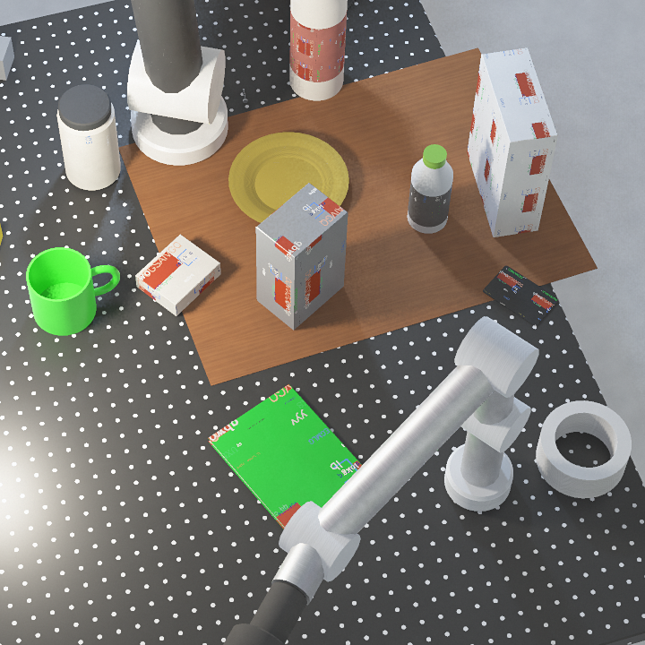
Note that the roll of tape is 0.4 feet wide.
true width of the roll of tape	0.4 feet
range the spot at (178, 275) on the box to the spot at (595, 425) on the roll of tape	2.1 feet
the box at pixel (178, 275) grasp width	0.3 feet
